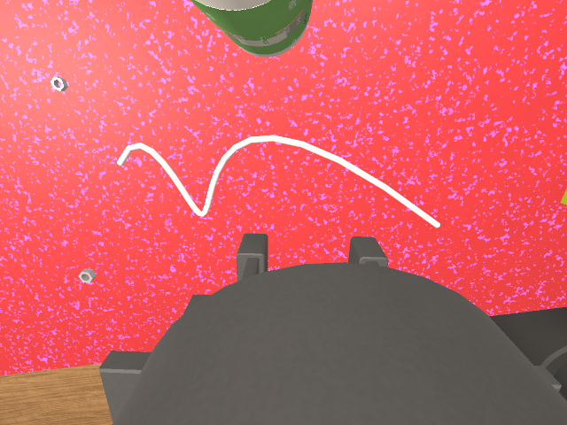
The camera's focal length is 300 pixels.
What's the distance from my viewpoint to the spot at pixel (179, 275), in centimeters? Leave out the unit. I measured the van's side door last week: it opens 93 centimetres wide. 31.2
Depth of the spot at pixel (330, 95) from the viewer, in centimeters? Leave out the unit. 24.5
